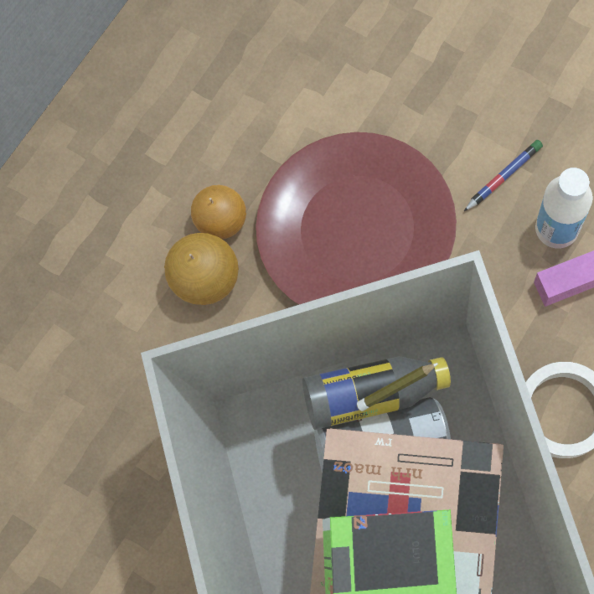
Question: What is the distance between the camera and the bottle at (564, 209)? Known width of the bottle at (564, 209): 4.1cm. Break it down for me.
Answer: Real span ≈ 4.1 cm (as stated)
Opposite edges: (542, 198), (586, 217)
Span in pixels = sqrt((586 - 542)^2 + (217 - 198)^2) = 48 px
Focal length ≈ 880 px
Depth = focal length * real span / span in pixels = 880 * 4.1 / 48 = 75.2 cm
